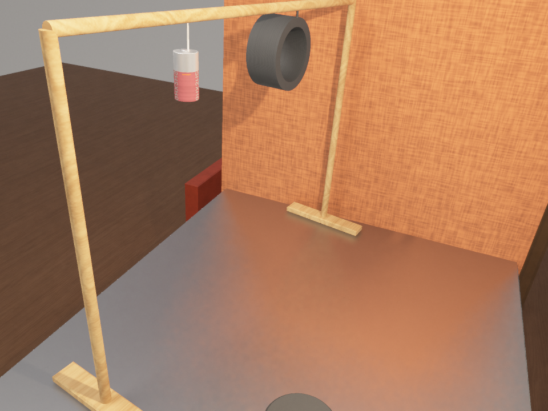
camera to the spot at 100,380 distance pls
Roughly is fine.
52 cm
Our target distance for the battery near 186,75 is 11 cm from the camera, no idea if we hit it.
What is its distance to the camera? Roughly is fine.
48 cm
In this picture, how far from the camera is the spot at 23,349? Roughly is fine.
176 cm
